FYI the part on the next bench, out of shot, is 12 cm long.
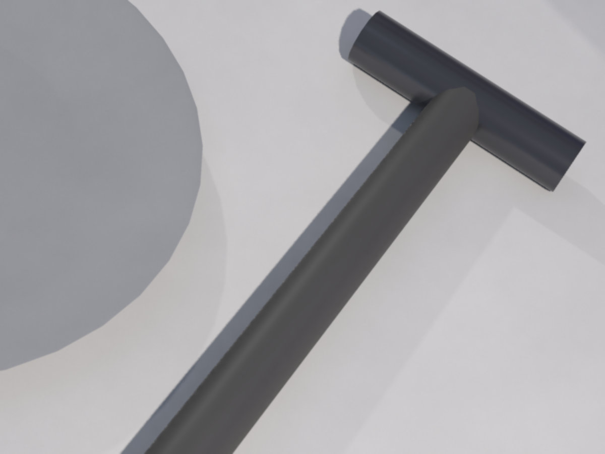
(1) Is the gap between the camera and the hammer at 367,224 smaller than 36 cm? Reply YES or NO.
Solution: NO
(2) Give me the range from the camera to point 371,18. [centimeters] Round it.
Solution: 60 cm, roughly.
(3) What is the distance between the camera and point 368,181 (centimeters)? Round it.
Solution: Its depth is about 56 cm.
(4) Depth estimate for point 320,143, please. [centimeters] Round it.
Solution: Close to 59 cm.
